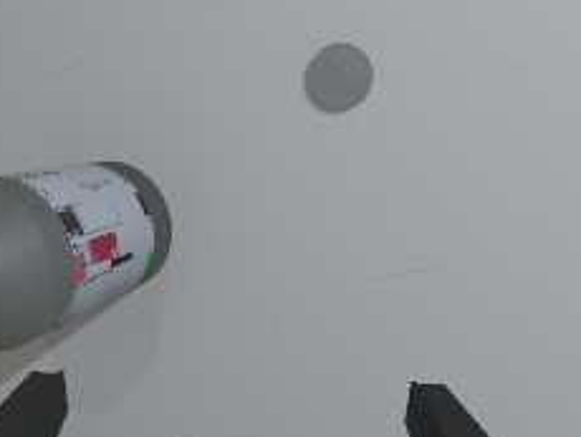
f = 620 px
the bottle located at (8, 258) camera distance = 16 cm
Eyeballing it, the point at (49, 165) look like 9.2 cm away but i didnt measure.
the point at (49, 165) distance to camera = 25 cm
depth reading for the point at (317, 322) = 22.9 cm
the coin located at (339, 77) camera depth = 21.1 cm
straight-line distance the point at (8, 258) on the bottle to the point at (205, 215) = 8.7 cm
